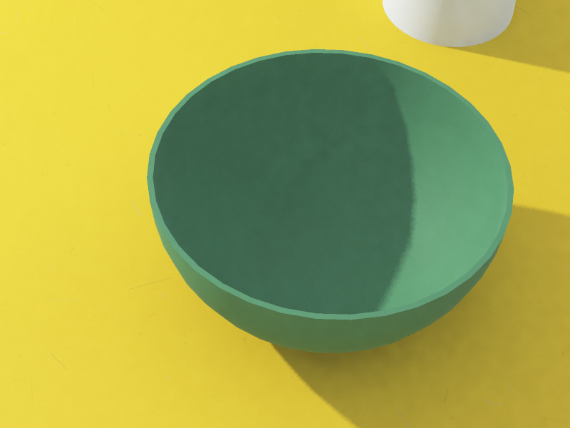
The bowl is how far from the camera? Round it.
I'd estimate 72cm.

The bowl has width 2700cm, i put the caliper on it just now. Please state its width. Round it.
2700cm can't be right. It looks like about 18cm.

